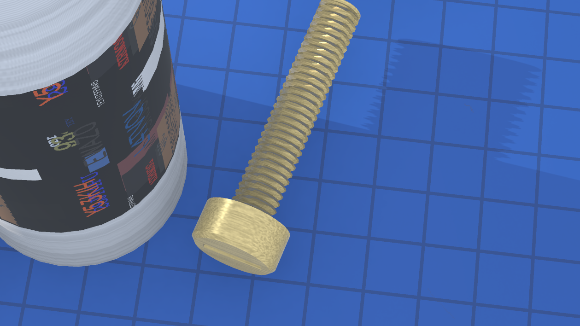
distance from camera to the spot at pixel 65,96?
33.5 centimeters
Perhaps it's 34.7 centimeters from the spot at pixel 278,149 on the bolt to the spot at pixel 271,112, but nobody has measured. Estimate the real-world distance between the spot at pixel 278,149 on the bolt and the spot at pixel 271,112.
1.7 centimeters
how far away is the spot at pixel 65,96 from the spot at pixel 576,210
21.2 centimeters
